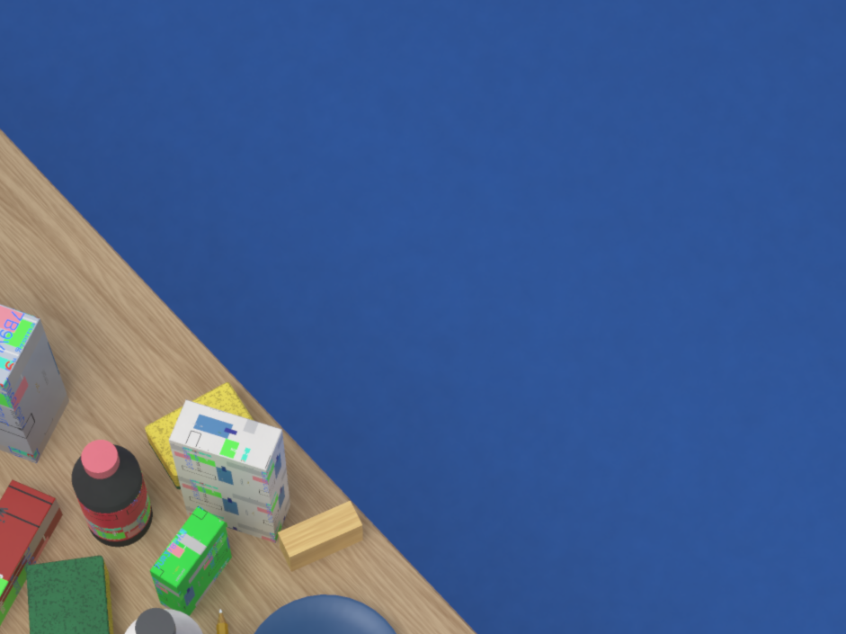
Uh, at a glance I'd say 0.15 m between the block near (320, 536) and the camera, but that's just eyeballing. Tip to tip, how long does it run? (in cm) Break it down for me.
Distance from the camera: about 152.2 cm
Edges: (282, 553), (358, 519)
Apparent size = sqrt((358 - 282)^2 + (553 - 519)^2) = 83 px
Focal length: about 1740 px
Physical size = distance from the camera * apparent size / focal length = 152.2 * 83 / 1740 = 7.3 cm
